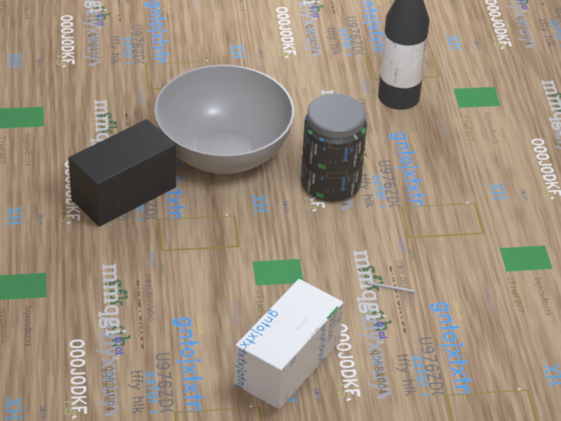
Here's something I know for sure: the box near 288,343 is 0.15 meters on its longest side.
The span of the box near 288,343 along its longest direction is 0.15 meters.
